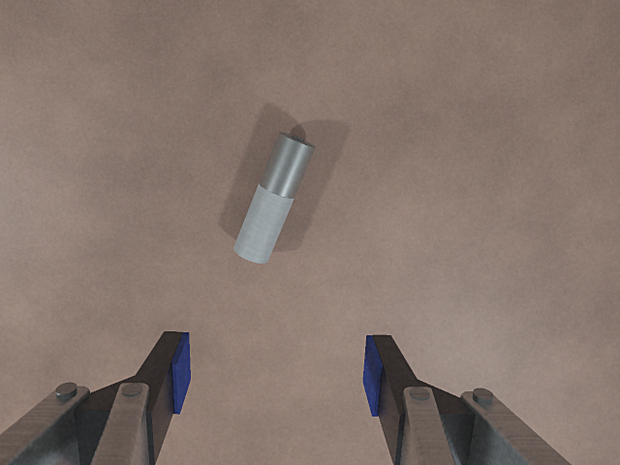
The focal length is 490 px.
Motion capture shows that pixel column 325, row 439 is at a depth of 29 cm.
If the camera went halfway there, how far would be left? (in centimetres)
14.5

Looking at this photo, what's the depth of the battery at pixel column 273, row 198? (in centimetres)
22.5

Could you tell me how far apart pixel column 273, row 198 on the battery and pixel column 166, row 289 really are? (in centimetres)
8.1

